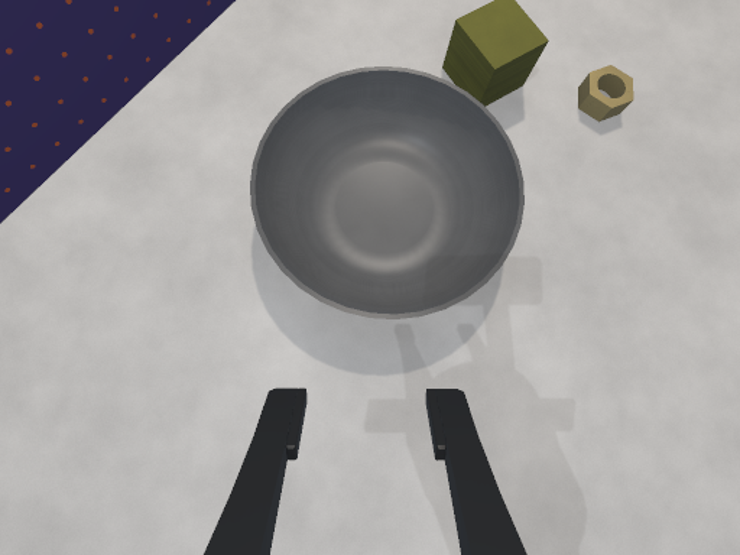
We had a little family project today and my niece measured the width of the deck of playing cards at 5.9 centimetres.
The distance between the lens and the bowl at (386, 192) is 30 centimetres.
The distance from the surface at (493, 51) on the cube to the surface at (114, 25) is 58 centimetres.
